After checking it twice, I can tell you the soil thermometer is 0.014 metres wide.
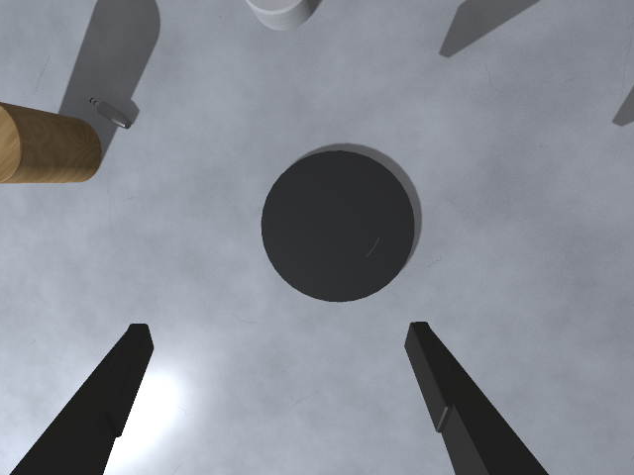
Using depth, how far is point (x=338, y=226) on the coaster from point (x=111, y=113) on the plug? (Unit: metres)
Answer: 0.173 m
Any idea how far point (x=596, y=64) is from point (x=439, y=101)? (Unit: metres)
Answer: 0.079 m
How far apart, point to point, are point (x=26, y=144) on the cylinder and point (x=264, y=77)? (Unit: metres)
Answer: 0.146 m
